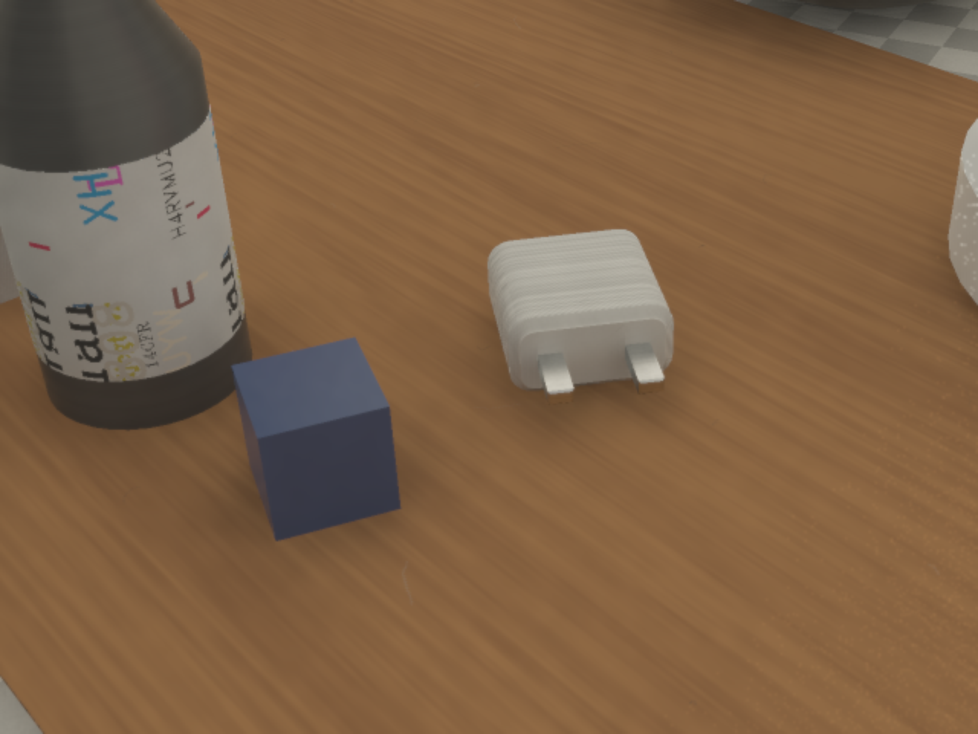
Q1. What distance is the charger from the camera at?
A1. 350 mm

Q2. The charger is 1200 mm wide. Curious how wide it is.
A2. 1200 mm can't be right. It looks like about 42 mm.

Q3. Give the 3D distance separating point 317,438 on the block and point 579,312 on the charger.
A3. 78 mm

